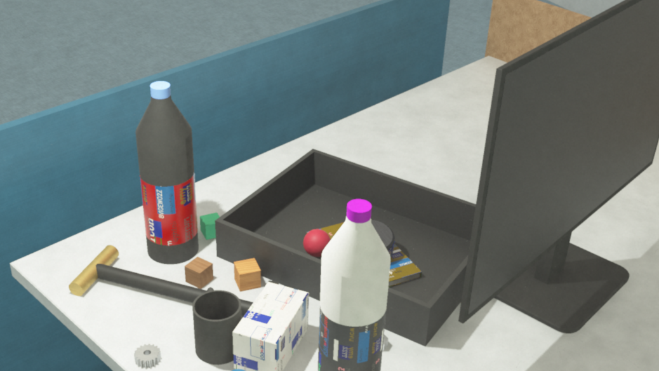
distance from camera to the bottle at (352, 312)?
around 1086 mm
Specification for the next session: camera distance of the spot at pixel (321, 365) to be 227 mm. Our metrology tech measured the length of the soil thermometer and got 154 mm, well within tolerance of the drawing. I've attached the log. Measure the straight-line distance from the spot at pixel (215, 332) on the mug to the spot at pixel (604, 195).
around 686 mm
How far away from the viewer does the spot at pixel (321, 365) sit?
around 1166 mm
